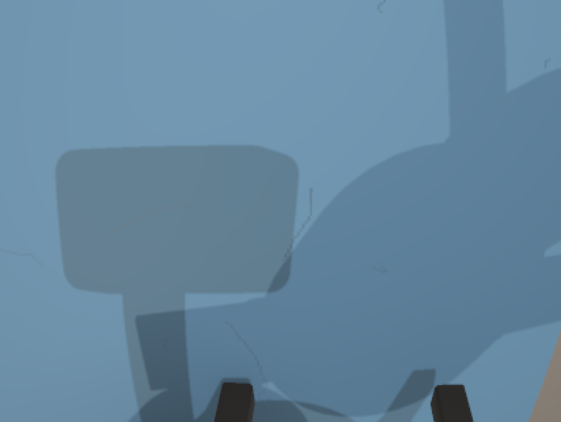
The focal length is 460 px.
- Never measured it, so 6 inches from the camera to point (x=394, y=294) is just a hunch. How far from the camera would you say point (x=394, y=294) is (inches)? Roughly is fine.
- 5 inches.
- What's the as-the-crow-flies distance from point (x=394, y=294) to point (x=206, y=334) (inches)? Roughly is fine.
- 2 inches.
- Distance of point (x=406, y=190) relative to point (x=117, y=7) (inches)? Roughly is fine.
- 3 inches.
